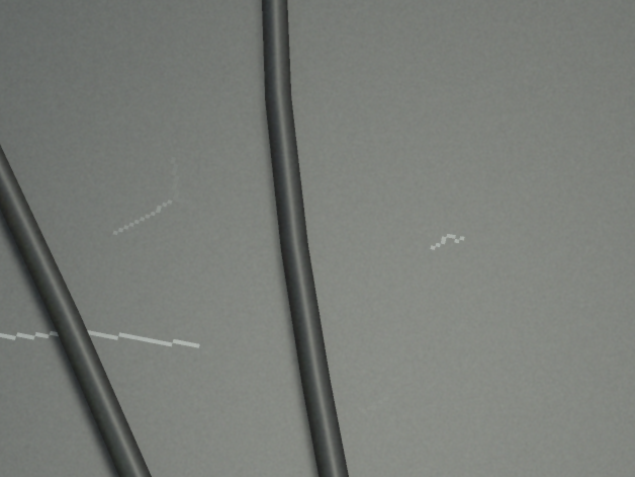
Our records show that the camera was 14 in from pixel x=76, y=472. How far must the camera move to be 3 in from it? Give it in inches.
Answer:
11 in
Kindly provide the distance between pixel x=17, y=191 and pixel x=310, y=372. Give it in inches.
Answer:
~2.2 in
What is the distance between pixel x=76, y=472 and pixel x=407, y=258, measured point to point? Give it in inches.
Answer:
~2.5 in
